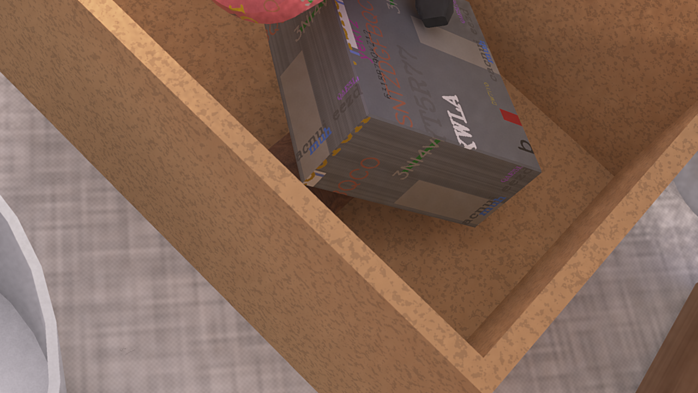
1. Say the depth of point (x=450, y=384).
27.9 centimeters
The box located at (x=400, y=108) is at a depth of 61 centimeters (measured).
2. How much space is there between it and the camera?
61 centimeters
